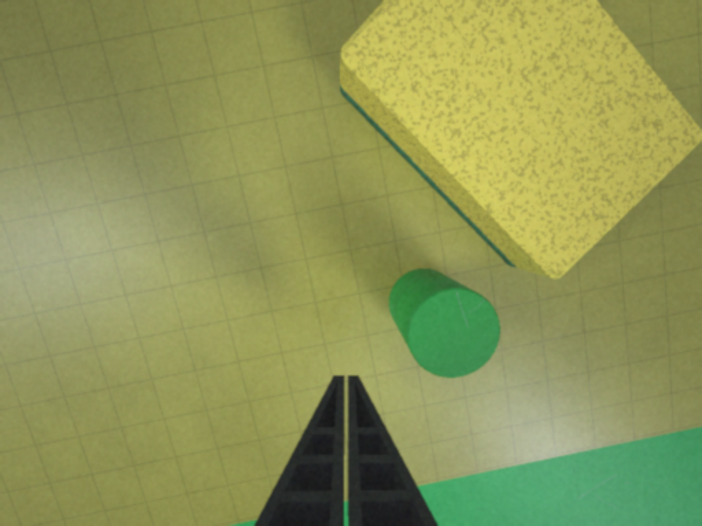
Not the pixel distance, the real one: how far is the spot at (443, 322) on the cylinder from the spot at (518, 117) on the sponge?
~2.6 inches
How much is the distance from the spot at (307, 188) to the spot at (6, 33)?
~4.6 inches
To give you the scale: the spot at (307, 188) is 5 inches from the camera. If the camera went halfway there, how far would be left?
2.5 inches
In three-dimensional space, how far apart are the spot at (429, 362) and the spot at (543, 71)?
~3.7 inches
